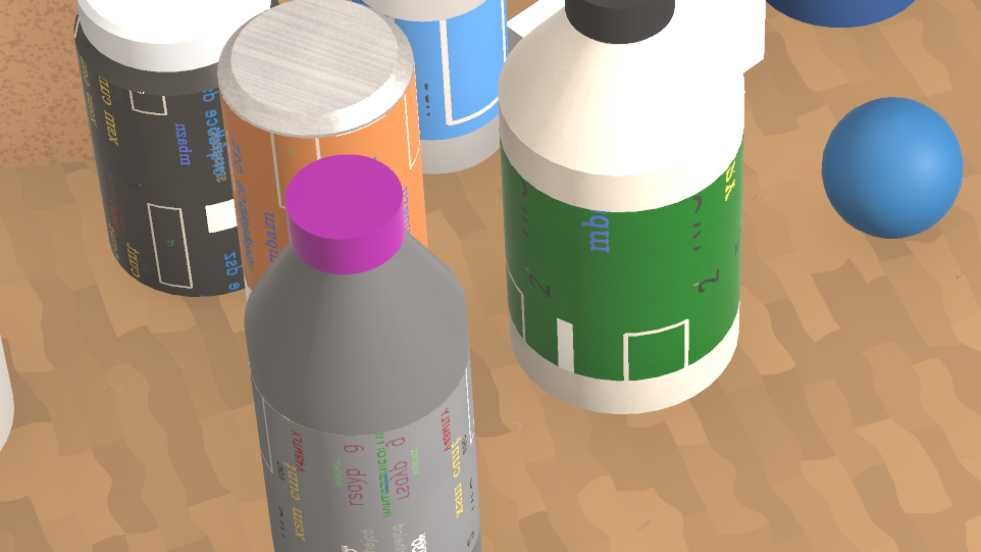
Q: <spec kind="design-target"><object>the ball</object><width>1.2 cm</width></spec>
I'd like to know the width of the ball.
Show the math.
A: Depth ~ 106.4 cm
Edge pixels: (822, 167), (962, 167)
Size in pixels = 962 - 822 = 140 px
Focal length ~ 3550 px
Actual size = depth * size in pixels / focal length = 106.4 * 140 / 3550 = 4.2 cm
